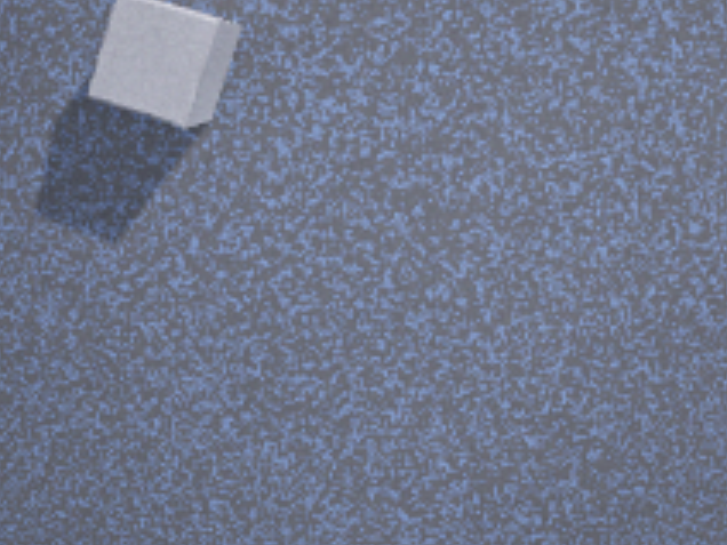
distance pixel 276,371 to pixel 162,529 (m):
0.06
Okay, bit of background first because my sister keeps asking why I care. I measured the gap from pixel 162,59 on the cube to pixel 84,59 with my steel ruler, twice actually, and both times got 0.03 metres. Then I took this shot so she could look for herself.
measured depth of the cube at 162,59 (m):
0.11
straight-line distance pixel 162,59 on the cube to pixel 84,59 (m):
0.03
